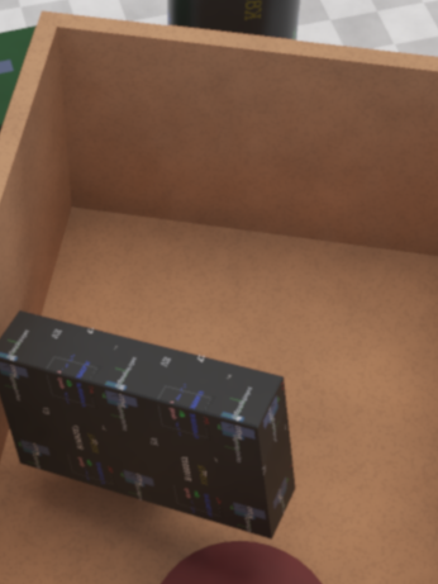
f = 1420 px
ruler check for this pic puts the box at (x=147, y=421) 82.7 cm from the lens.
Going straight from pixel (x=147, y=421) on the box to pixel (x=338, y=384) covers 22.1 cm.
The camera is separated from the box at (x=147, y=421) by 82.7 cm.
